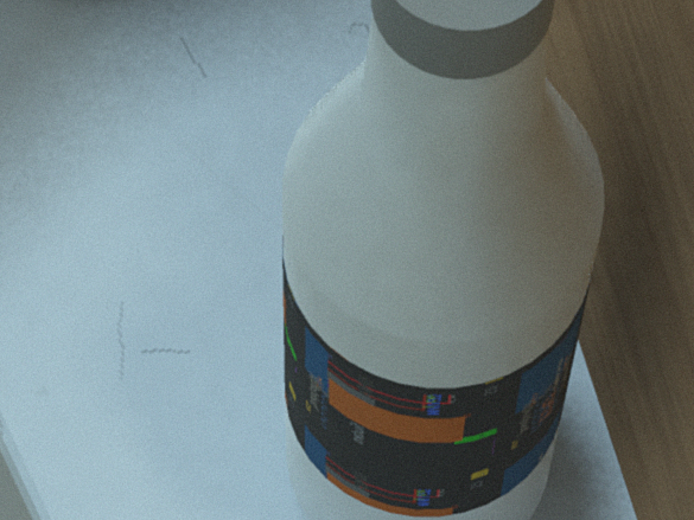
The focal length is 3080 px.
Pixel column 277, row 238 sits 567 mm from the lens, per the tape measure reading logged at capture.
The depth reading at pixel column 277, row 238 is 567 mm.
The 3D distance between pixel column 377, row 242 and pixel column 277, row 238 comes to 138 mm.
